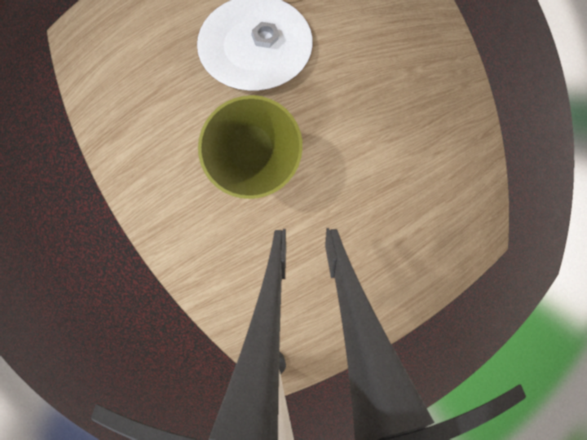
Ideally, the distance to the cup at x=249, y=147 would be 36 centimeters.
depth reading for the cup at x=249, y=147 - 29 centimeters
